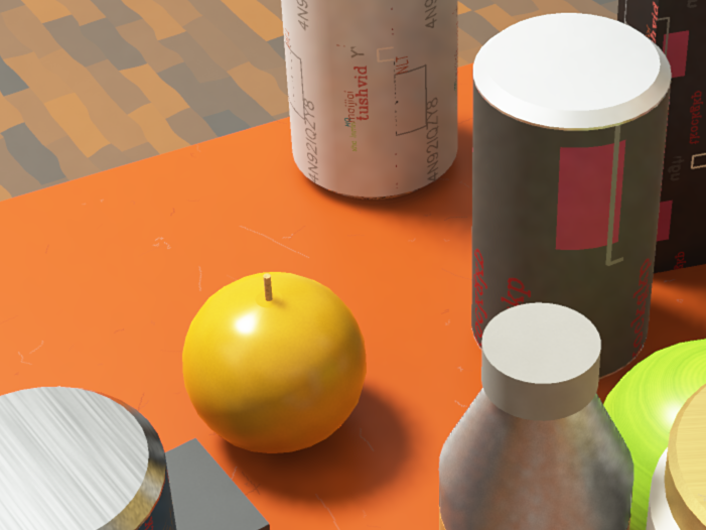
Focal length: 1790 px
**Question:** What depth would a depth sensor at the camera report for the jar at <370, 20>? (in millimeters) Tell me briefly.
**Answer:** The camera is separated from the jar at <370, 20> by 676 mm.

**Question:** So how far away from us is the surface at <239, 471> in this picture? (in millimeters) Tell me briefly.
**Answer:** The camera sees the surface at <239, 471> at a depth of 625 mm.

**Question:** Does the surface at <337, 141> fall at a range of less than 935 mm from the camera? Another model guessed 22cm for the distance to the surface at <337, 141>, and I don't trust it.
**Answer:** Yes.

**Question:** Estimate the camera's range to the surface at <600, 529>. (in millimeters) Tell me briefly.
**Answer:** Relative to the camera, the surface at <600, 529> sits at a depth of 465 mm.

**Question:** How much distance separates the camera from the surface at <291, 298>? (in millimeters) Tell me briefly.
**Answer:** The z-distance from the camera to the surface at <291, 298> is 605 mm.

